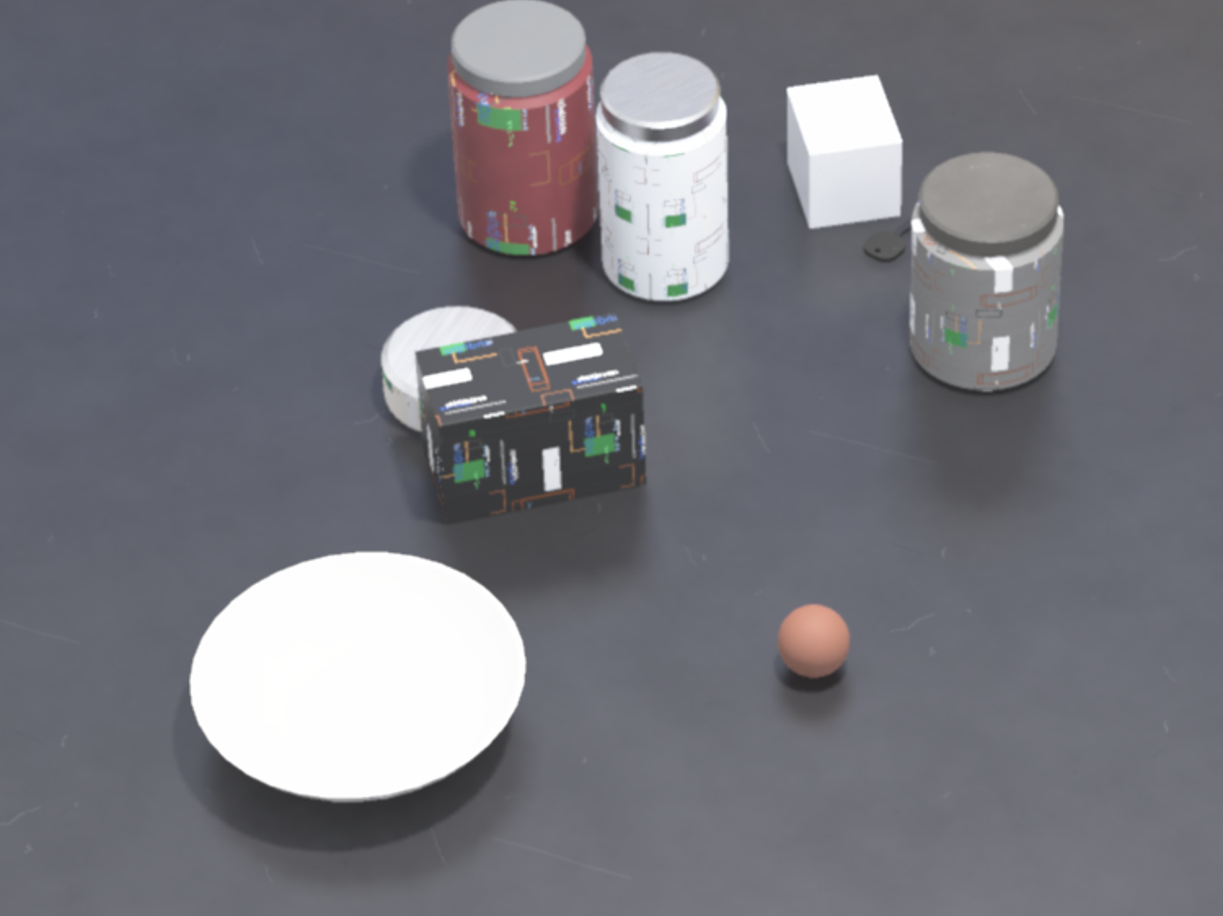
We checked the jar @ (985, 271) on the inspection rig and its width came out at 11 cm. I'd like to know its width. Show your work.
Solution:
True size = 11.0 cm (given)
No estimate is needed, so the answer is 11.0 cm.
